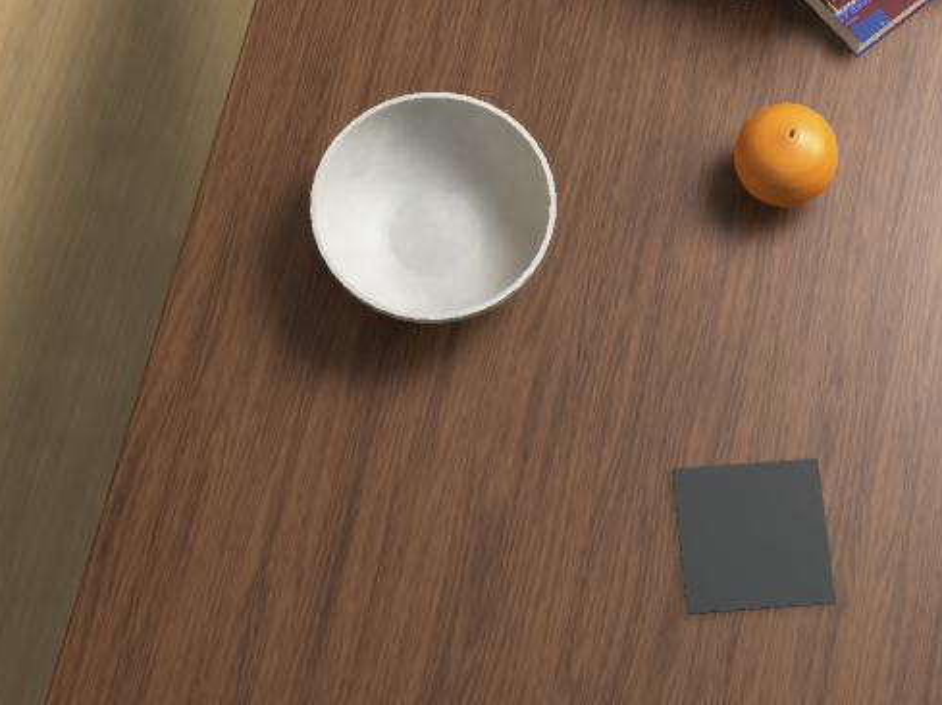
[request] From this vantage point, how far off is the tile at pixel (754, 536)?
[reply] The tile at pixel (754, 536) is at a depth of 1.24 m.
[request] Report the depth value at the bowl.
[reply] The distance between the lens and the bowl is 1.3 m.
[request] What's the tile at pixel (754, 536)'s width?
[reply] The true width of the tile at pixel (754, 536) is 0.08 m.
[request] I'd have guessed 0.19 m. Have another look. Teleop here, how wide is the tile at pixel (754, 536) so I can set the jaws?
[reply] For the tile at pixel (754, 536), the width is 0.08 m.
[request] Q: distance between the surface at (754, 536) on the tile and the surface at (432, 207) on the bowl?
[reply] Measured point to point, the surface at (754, 536) on the tile and the surface at (432, 207) on the bowl are 0.27 m apart.
